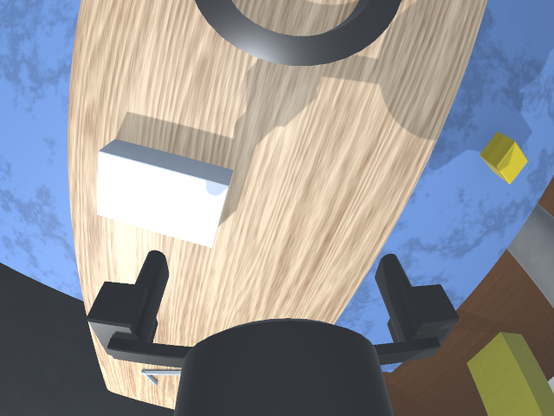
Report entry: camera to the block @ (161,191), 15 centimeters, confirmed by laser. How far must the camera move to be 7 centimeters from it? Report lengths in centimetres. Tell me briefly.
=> It works out to 8 centimeters.
